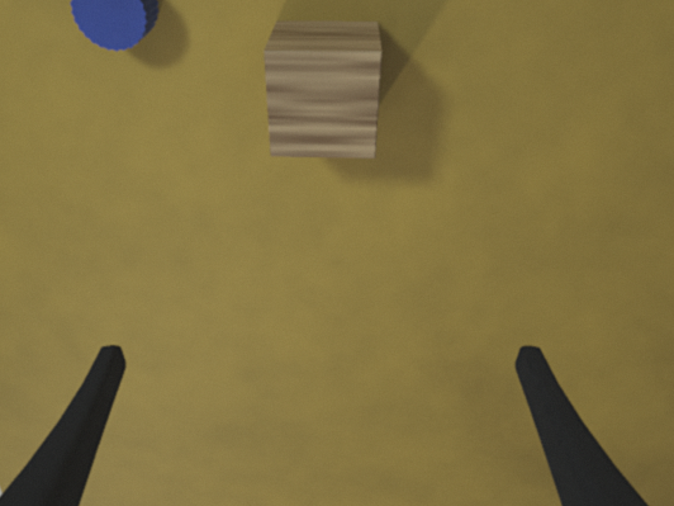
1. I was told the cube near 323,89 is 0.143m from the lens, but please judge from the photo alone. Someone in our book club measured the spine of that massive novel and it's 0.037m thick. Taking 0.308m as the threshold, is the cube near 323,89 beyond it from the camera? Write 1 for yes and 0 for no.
0
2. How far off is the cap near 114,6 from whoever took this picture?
0.206m
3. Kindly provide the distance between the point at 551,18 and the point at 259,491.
0.4m
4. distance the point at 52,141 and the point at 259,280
0.13m
